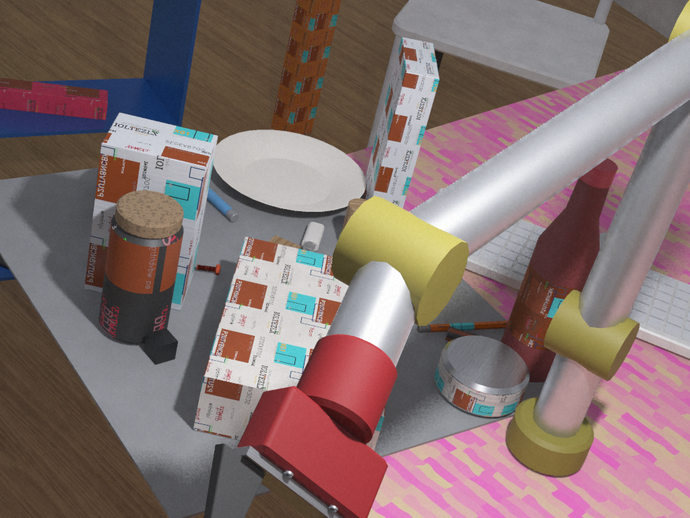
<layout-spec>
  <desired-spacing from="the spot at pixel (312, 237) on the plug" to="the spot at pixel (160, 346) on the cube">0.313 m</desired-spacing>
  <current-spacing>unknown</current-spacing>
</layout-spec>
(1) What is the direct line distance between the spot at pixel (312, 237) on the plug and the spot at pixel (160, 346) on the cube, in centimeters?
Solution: 27.3 centimeters
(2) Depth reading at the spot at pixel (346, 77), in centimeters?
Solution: 335 centimeters
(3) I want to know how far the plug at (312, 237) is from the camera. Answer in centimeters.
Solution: 128.1 centimeters
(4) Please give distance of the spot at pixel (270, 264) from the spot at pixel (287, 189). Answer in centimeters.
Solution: 24.8 centimeters
